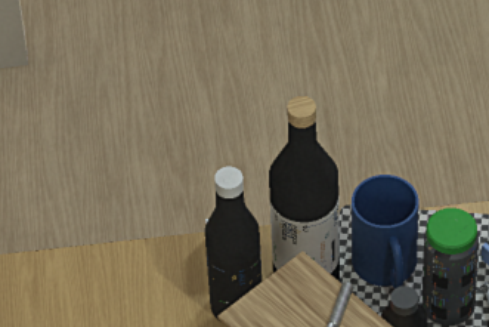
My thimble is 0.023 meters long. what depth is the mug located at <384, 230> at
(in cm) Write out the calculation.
Actual size ≈ 12.7 cm
Edges: (384, 175), (384, 286)
Size in the image = 286 - 175 = 111 px
Focal length ≈ 2790 px
Distance = focal length · actual size / size in the image = 2790 · 12.7 / 111 = 319.2 cm
